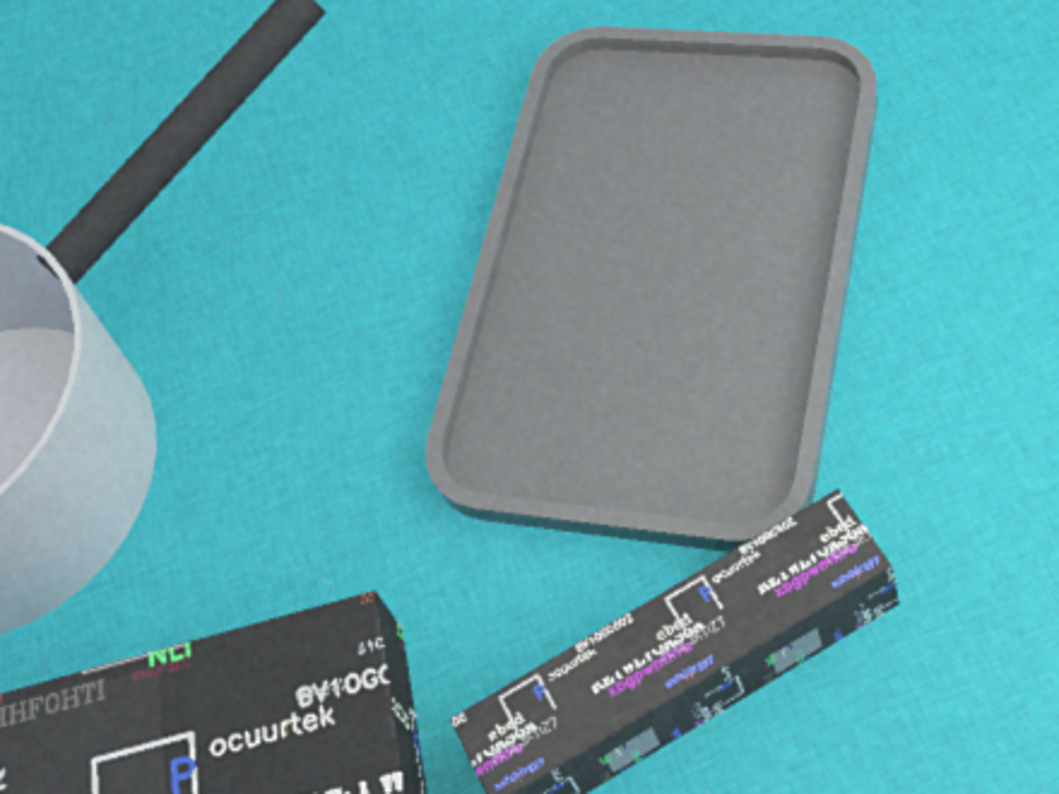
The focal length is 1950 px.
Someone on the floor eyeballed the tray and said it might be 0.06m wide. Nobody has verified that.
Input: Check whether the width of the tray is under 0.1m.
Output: no
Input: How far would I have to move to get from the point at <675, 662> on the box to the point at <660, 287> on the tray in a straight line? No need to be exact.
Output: 0.2m
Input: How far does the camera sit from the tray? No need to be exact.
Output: 0.91m
